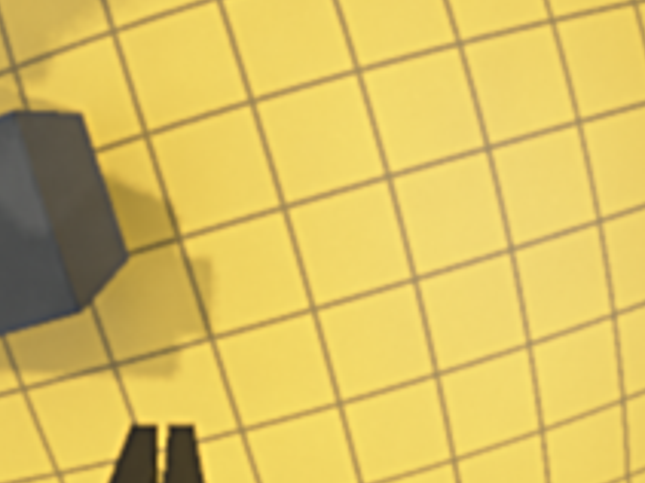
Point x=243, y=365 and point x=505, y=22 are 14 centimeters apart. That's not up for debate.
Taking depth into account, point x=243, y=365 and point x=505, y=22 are 14 centimeters apart.
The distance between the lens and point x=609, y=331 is 23 centimeters.
